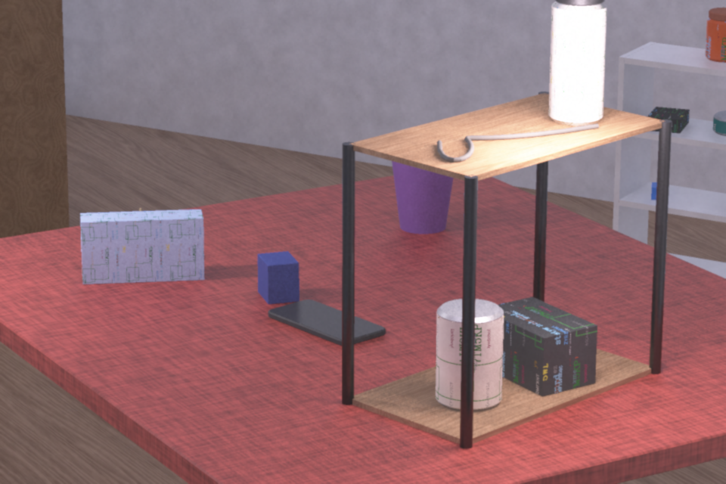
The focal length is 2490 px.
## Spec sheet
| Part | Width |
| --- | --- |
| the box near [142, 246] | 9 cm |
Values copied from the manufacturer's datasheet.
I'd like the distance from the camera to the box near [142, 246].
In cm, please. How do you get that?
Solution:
Physical span ≈ 9.0 cm (as stated)
Edges: (141, 211), (143, 281)
Span in pixels = √((143 − 141)² + (281 − 211)²) = 70 px
Depth = focal length × physical span ÷ span in pixels = 2490 × 9.0 ÷ 70 = 320.1 cm
